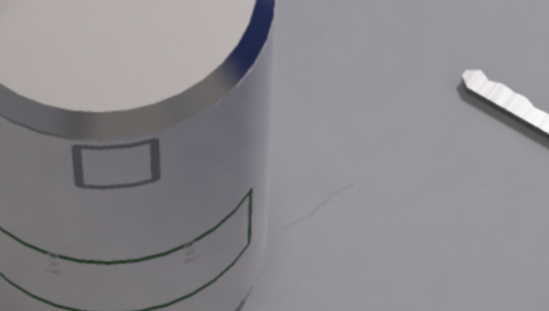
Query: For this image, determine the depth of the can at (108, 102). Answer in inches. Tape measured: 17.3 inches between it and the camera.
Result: 17.3
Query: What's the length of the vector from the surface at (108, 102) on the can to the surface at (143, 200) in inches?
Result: 1.1
